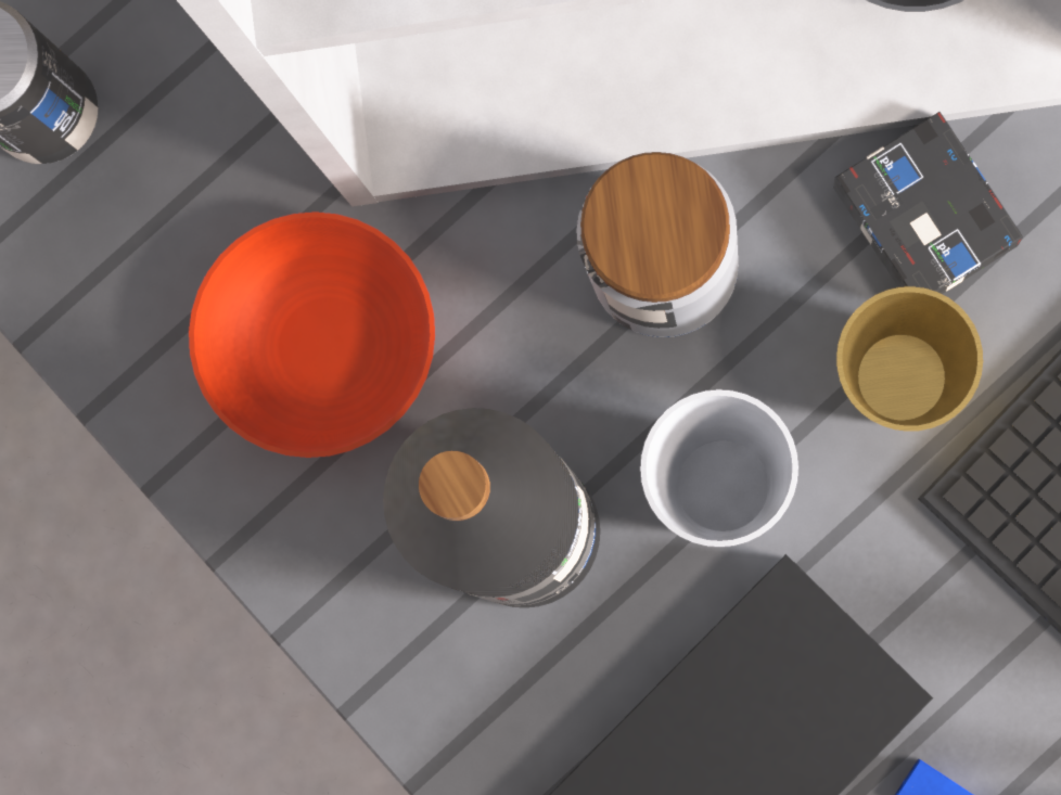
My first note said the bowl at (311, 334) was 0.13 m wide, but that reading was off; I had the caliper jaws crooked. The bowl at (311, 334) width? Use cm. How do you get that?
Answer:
Distance ≈ 129.2 cm
Endpoints: (189, 335), (434, 335)
Size in the image = 434 − 189 = 245 px
Focal length ≈ 2270 px
Actual size = distance × size in the image ÷ focal length = 129.2 × 245 ÷ 2270 = 13.9 cm
